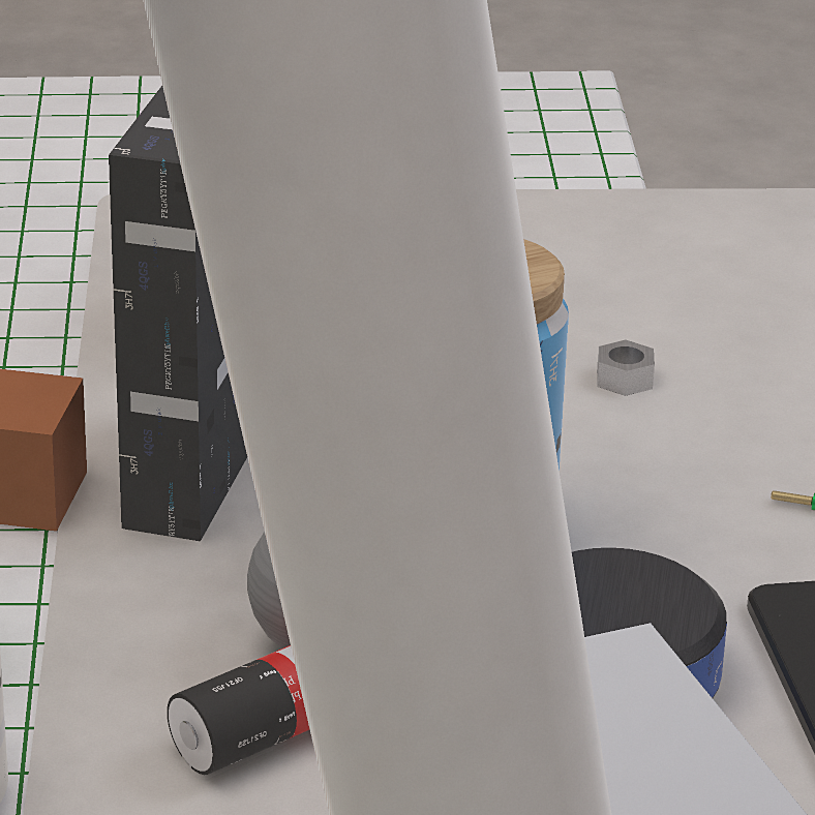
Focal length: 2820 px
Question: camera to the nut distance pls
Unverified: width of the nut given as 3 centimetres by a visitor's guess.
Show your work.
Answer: True size ~ 2.6 cm
Opposite edges: (597, 368), (654, 368)
Apparent size = 654 - 597 = 57 px
Depth = focal length * true size / apparent size = 2820 * 2.6 / 57 = 128.6 cm
